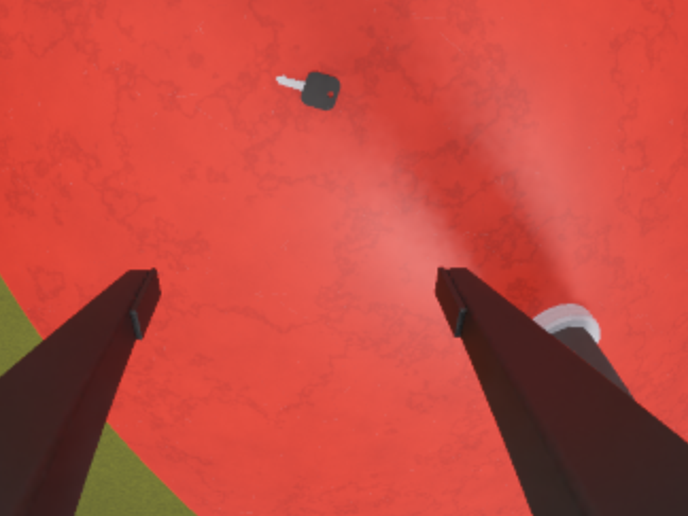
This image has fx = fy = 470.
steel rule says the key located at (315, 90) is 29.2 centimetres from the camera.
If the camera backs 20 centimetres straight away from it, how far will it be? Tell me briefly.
That comes to 49.2 centimetres.
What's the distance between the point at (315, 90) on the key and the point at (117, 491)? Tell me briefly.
I get 218.3 centimetres.
